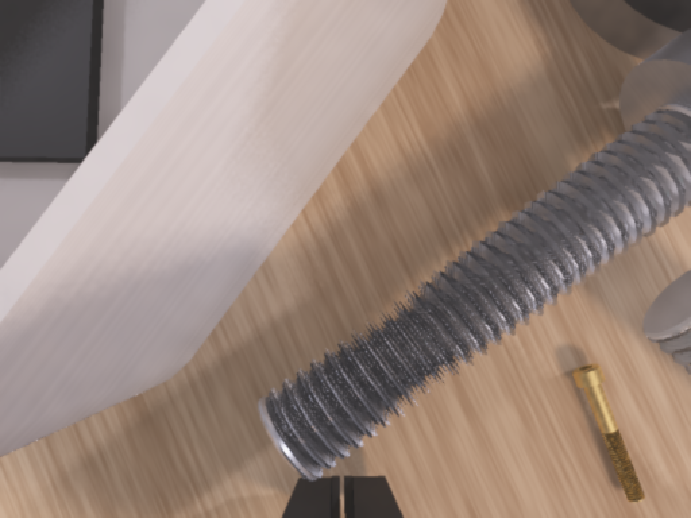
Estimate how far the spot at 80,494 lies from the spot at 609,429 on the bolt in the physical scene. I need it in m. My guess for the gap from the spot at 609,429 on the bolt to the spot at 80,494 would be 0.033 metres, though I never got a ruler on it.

0.121 m

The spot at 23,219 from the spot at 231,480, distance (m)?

0.078 m

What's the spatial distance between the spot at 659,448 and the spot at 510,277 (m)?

0.061 m

